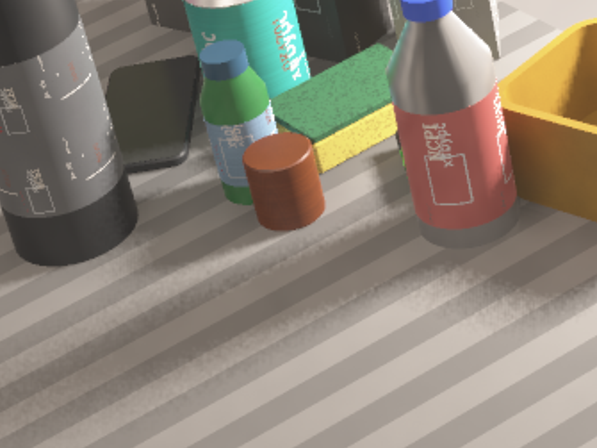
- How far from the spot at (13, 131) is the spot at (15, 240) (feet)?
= 0.3
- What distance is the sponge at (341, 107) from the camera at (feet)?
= 4.5
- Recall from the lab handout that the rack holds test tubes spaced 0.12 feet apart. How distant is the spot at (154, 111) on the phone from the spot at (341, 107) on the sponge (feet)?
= 0.5
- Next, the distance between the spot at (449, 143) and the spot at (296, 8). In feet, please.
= 1
